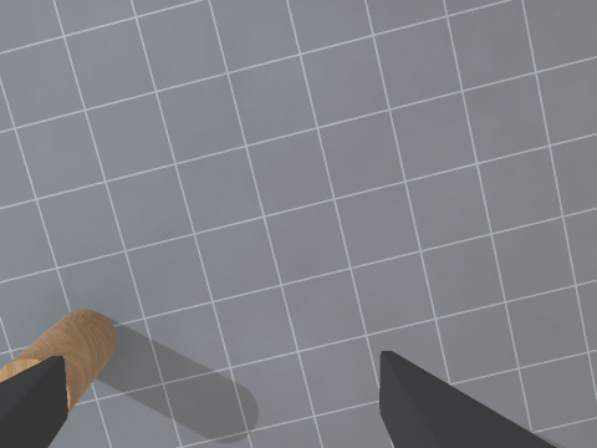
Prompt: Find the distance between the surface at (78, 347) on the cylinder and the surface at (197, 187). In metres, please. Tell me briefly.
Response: Around 0.087 m.

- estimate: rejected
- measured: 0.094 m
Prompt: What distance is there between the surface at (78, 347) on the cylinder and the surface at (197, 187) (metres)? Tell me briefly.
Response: It's 0.094 m, as stated.

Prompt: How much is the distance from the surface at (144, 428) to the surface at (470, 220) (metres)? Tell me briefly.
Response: Straight line: 0.2 m.

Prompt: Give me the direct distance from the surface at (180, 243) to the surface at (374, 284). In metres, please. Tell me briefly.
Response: I get 0.101 m.

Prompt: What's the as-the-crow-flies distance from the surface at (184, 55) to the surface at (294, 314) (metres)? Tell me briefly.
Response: It comes to 0.14 m.

